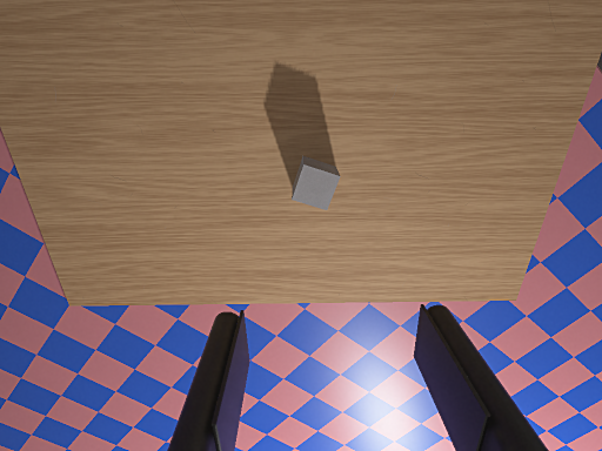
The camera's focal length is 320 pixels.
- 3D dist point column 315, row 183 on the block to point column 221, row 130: 71 millimeters
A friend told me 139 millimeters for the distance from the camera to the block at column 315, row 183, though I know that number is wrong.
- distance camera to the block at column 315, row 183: 200 millimeters
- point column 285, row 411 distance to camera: 330 millimeters
